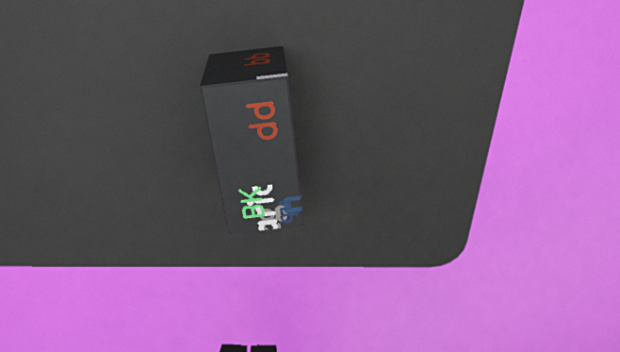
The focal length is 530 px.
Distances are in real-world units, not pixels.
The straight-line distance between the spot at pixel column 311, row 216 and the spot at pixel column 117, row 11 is 13 cm.
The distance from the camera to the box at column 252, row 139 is 20 cm.
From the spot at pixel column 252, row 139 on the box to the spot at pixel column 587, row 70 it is 15.8 cm.
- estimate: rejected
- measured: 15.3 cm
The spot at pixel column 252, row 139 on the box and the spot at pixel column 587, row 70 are 15.3 cm apart.
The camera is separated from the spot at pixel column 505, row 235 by 27.6 cm.
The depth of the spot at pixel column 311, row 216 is 26.1 cm.
